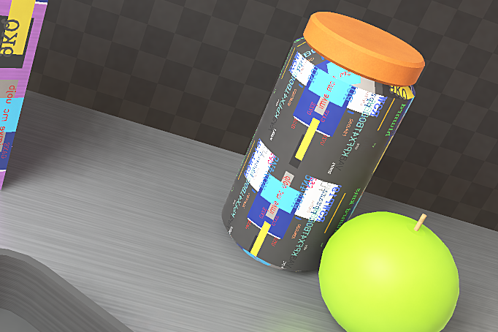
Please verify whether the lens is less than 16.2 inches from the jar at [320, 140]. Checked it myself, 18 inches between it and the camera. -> No.
